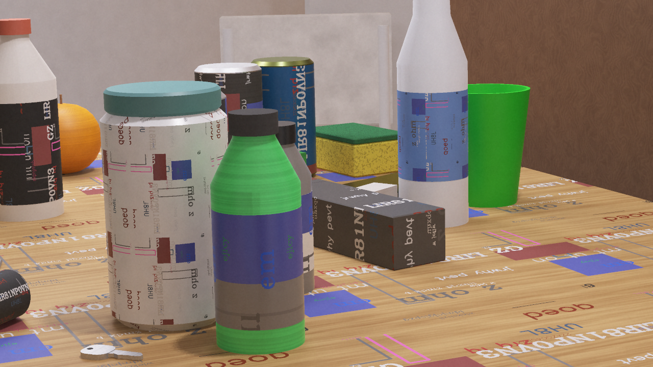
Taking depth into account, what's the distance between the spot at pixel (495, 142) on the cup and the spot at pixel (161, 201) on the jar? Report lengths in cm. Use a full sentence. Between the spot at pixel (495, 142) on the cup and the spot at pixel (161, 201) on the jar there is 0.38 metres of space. The distance from the spot at pixel (495, 142) on the cup to the spot at pixel (161, 201) on the jar is 38 cm.
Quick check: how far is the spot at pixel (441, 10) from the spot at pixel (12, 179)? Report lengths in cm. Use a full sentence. From the spot at pixel (441, 10) to the spot at pixel (12, 179) it is 34.9 cm.
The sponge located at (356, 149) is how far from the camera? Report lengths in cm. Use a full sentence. The distance from the camera to the sponge located at (356, 149) is 117.9 cm.
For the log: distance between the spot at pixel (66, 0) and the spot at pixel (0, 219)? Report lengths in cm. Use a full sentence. The spot at pixel (66, 0) and the spot at pixel (0, 219) are 260.4 cm apart.
